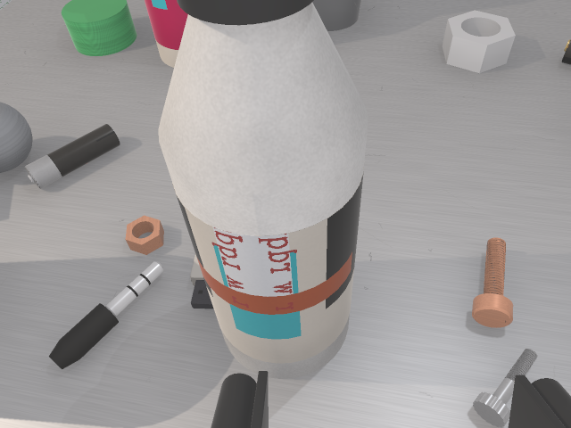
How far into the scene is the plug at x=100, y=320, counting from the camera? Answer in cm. 19.9 centimeters.
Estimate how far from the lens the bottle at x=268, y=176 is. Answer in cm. 10.7 centimeters.
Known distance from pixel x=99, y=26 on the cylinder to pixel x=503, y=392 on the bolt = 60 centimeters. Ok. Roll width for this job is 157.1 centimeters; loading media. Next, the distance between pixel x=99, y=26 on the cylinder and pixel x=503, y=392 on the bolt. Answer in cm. 60 centimeters.
